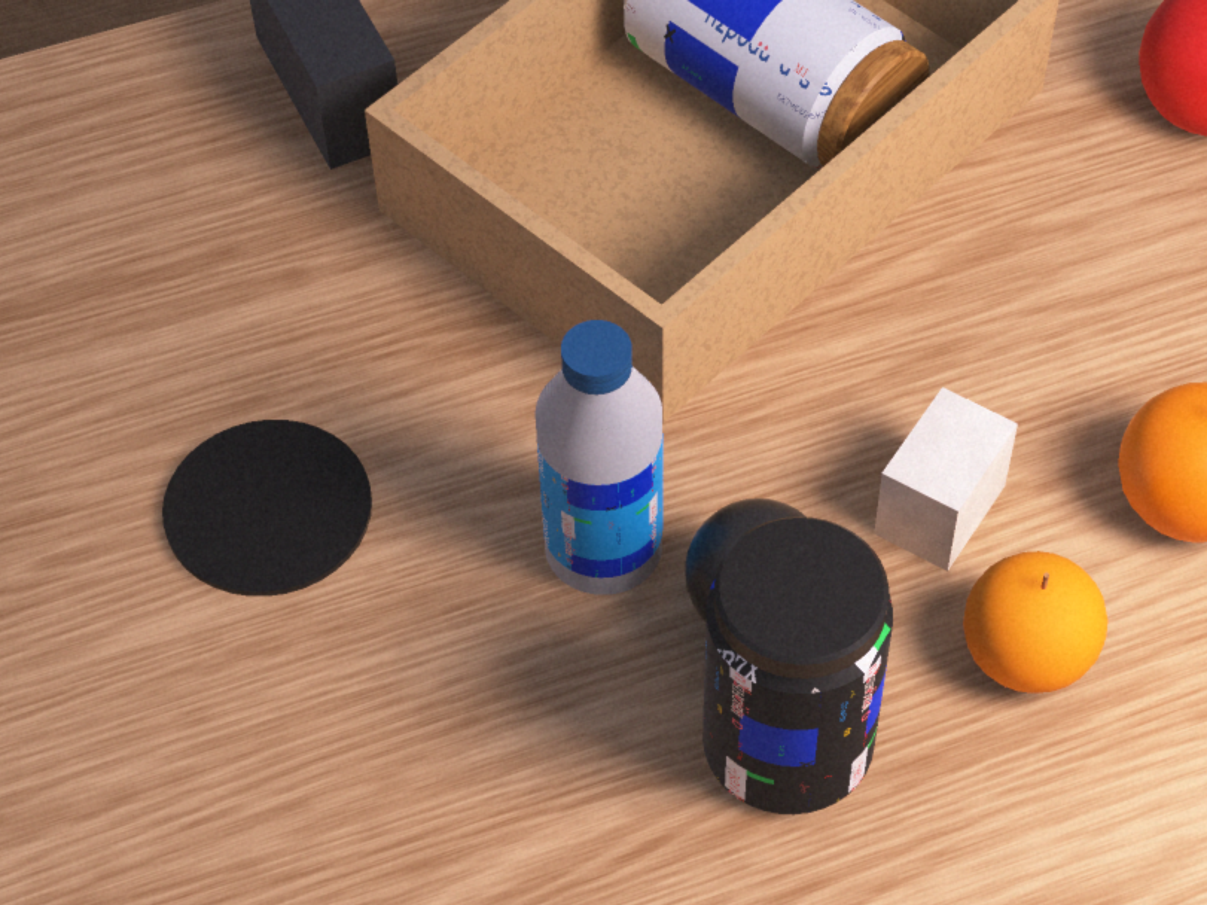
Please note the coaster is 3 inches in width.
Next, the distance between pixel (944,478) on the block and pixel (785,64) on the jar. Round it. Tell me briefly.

7 inches

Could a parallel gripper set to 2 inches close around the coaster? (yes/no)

no

